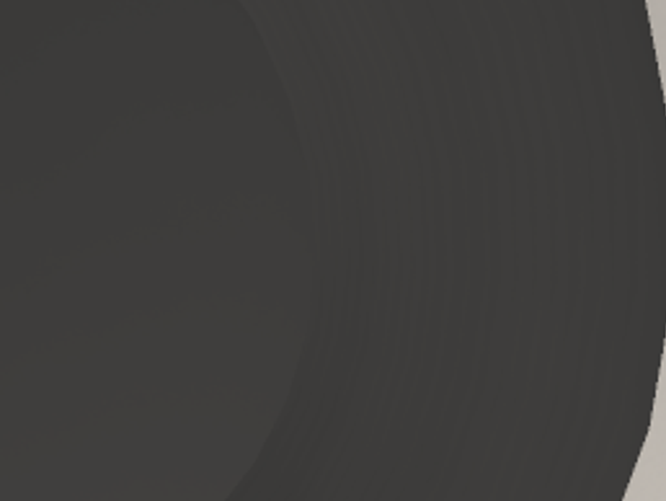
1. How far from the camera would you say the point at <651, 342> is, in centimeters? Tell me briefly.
I'd say 16.2 cm.
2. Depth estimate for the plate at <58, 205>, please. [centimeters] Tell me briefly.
Roughly 17.7 cm.
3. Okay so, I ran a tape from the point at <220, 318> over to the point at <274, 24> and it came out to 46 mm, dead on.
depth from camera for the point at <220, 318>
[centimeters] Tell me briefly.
The depth is 18.1 cm.
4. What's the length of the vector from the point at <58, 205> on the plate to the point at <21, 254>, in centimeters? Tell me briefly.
1 cm
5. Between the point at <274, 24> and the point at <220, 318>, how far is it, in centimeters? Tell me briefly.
No need to estimate: it's 4.6 cm.
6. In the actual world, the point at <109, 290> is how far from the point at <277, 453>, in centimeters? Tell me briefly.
It comes to 3.7 cm.
